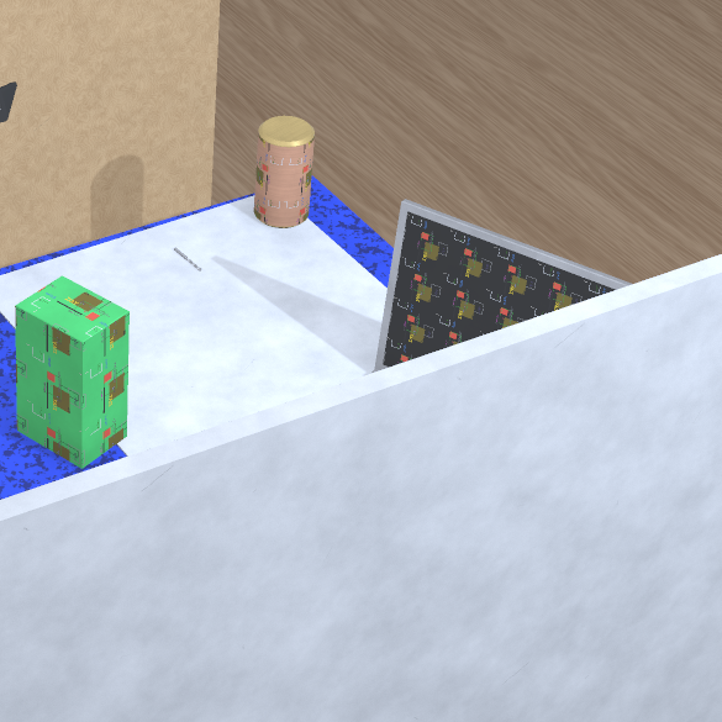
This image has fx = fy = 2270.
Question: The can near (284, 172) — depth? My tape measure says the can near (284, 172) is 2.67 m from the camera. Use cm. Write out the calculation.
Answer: Depth = 267.0 cm (your figure)
No estimate is needed, so the answer is 267.0 cm.
